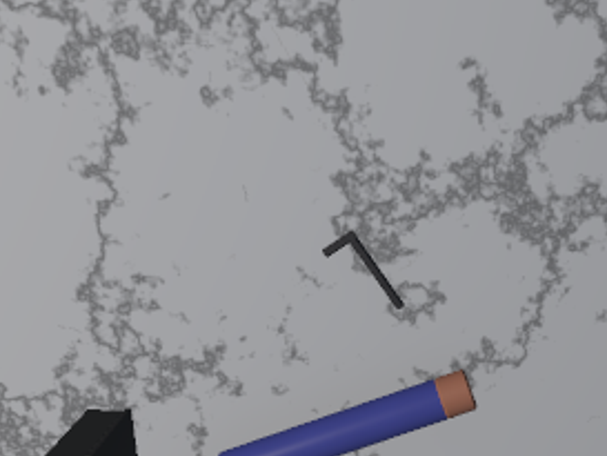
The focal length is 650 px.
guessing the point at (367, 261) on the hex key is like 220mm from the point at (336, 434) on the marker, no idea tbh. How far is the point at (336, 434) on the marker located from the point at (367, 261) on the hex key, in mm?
69mm or so.
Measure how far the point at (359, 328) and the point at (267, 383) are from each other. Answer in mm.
~44mm
